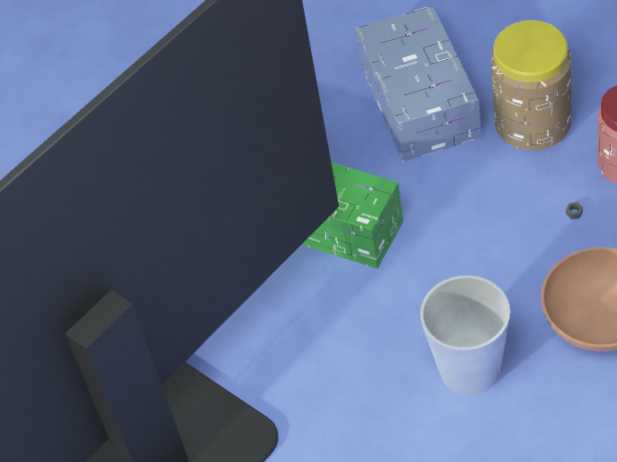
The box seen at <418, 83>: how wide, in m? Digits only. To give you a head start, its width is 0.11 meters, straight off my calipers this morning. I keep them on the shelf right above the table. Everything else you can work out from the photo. 0.11
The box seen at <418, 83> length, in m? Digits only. 0.18
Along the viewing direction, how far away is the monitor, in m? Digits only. 1.66
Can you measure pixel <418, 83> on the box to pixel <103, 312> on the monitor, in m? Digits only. 0.6
